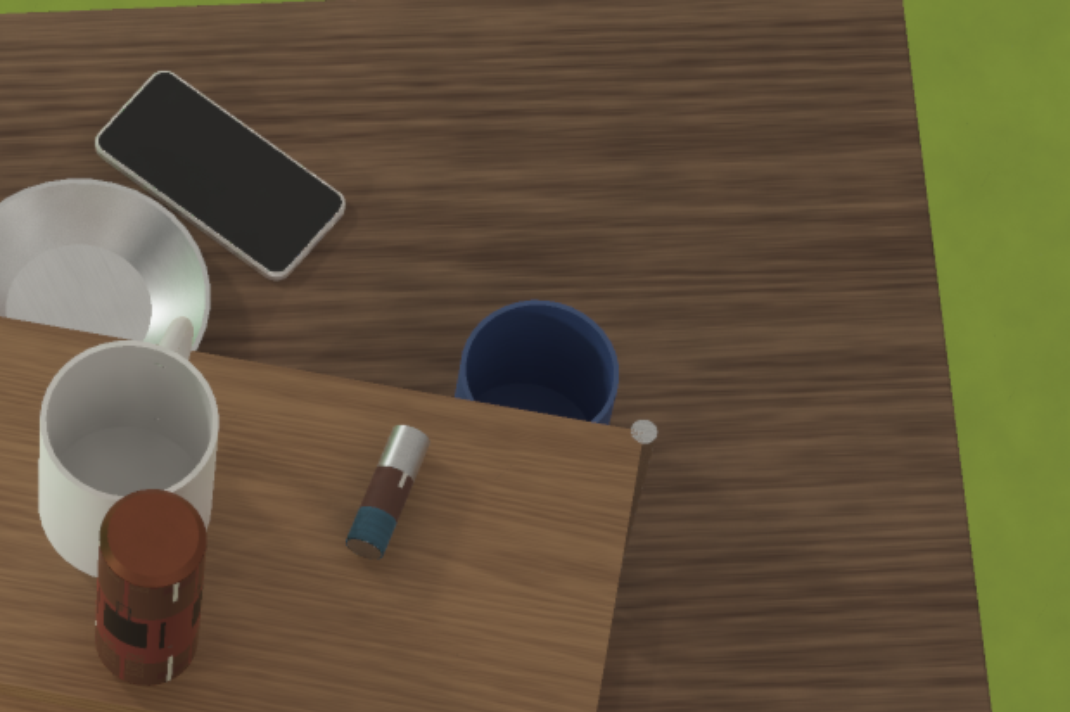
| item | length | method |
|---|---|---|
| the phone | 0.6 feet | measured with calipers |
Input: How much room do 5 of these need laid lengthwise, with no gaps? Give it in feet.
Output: 3
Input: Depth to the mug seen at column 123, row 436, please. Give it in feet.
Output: 12.1
